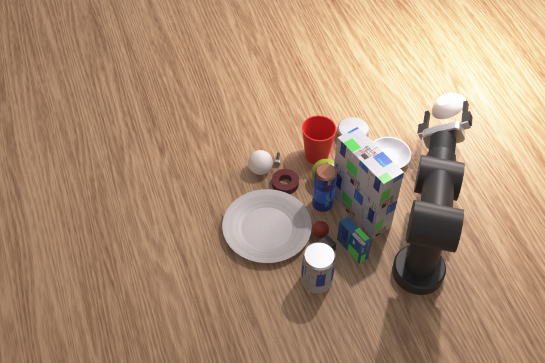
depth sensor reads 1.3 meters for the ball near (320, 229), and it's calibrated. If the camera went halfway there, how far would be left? 0.65 meters
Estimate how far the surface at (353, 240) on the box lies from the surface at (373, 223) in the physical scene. 0.05 meters
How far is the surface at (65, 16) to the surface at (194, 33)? 0.3 meters
